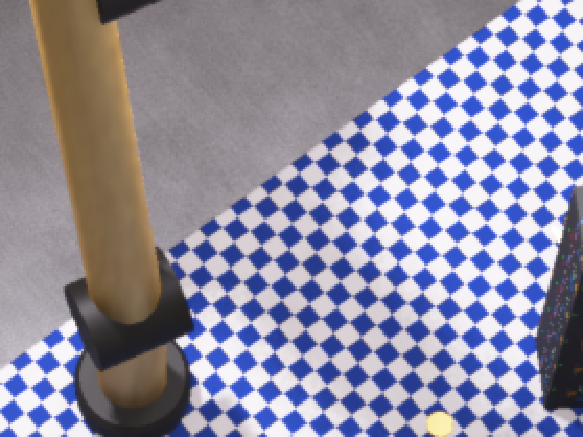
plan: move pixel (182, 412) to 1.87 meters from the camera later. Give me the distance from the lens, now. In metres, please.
2.57 meters.
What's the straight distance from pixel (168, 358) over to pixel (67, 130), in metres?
0.4 meters.
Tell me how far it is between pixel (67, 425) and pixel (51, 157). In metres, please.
0.84 meters.
